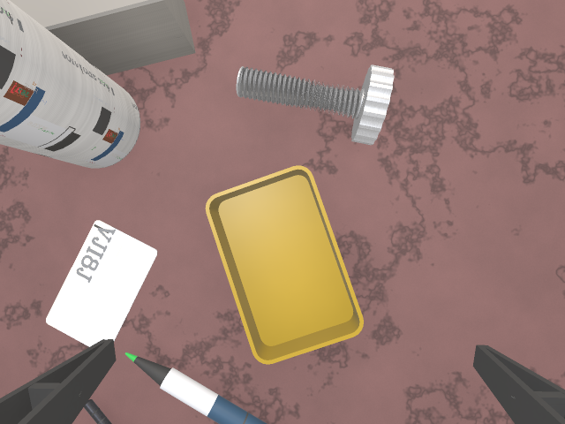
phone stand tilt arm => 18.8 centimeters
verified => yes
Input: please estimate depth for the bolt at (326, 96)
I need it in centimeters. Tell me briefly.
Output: The bolt at (326, 96) has a depth from the camera of 20 centimeters.
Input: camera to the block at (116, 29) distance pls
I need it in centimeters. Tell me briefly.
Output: The camera is separated from the block at (116, 29) by 19.7 centimeters.
